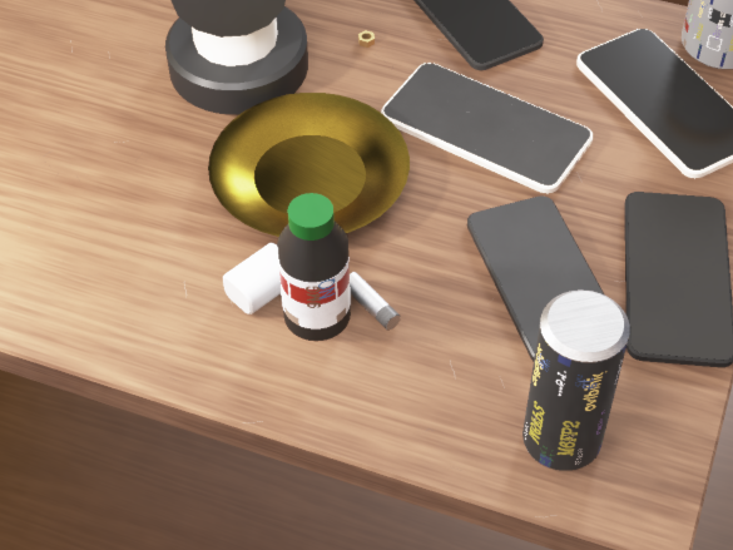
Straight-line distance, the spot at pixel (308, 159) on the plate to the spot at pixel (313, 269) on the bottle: 18.9 cm.
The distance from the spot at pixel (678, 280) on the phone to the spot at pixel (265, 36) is 37.8 cm.
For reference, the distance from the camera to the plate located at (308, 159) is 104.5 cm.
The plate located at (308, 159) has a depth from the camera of 104.5 cm.
